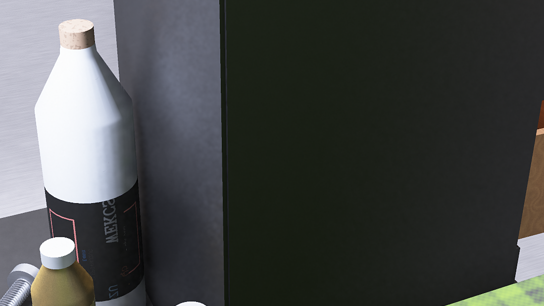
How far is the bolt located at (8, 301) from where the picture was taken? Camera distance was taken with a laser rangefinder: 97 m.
I think there's been a mix-up: it looks like 97.4 cm, not 97 m.
